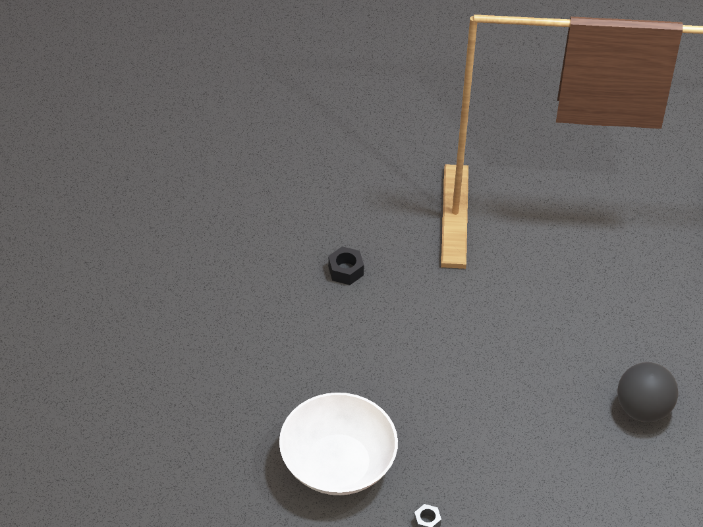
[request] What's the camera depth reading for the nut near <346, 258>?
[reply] 2.08 m
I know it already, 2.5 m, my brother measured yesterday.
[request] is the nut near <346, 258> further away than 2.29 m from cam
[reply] yes
